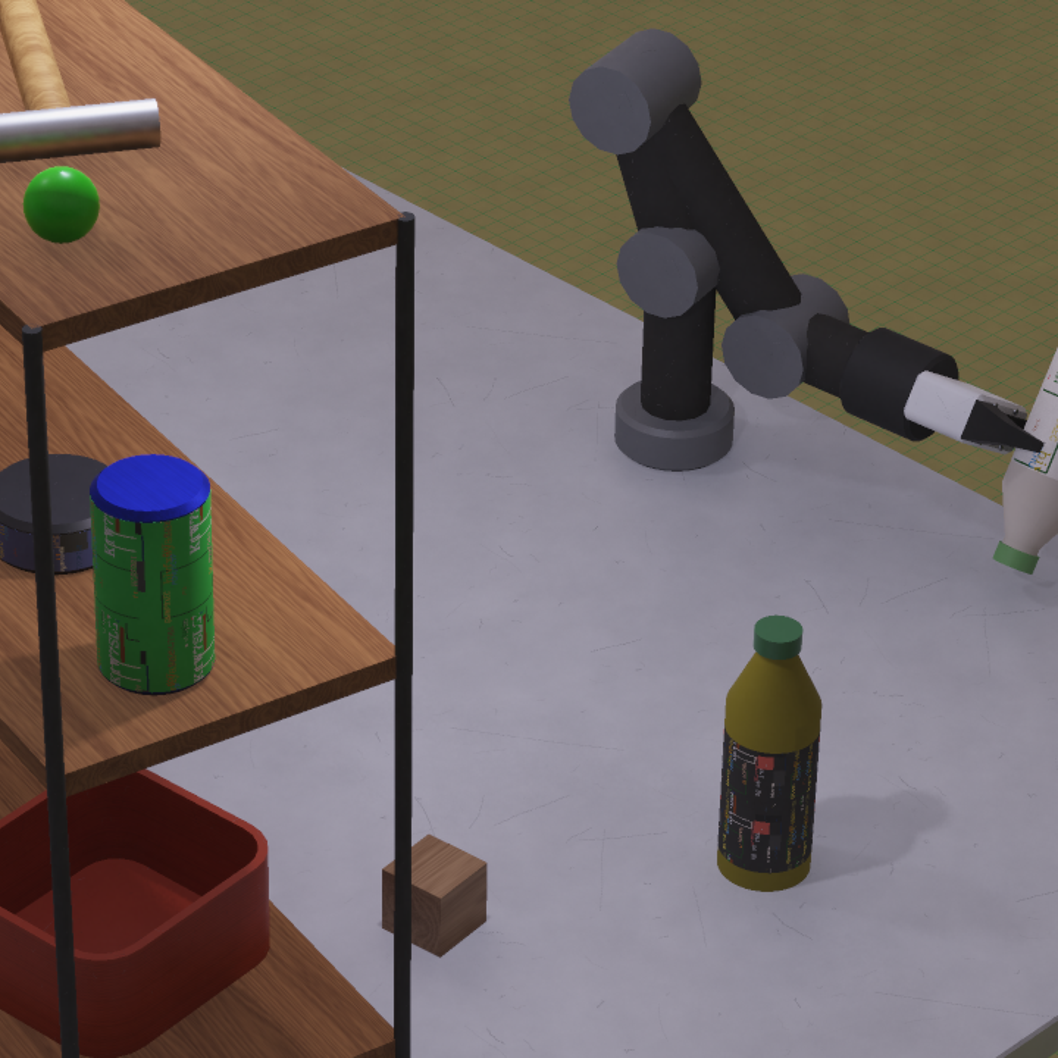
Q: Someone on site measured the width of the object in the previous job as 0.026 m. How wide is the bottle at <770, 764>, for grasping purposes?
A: around 0.06 m
